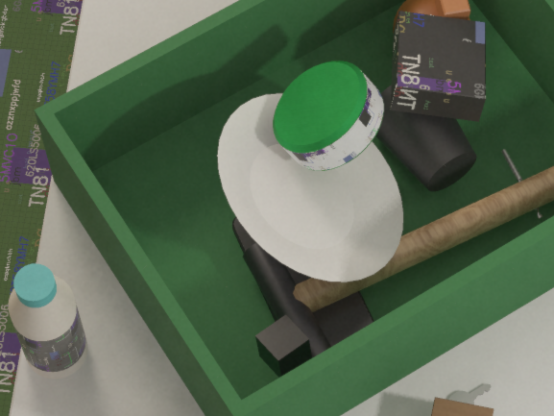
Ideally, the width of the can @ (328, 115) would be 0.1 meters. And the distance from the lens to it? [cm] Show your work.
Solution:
Actual span ≈ 8.3 cm
Opposite edges: (289, 154), (366, 77)
Span in pixels = √((366 - 289)² + (154 - 77)²) = 109 px
Focal length ≈ 1940 px
Depth = focal length · actual span / span in pixels = 1940 · 8.3 / 109 = 147.7 cm
